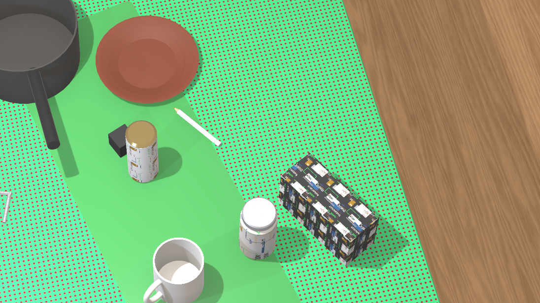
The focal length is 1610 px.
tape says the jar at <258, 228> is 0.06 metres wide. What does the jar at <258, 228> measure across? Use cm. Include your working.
True size ≈ 6.0 cm (given)
No estimate is needed, so the answer is 6.0 cm.
